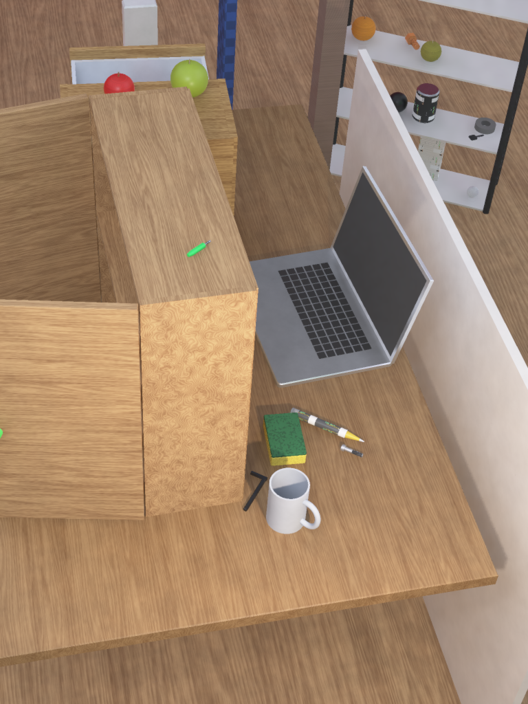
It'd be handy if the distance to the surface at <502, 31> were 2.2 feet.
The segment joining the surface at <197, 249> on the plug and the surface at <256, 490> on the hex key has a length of 1.7 feet.
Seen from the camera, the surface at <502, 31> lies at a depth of 15.5 feet.
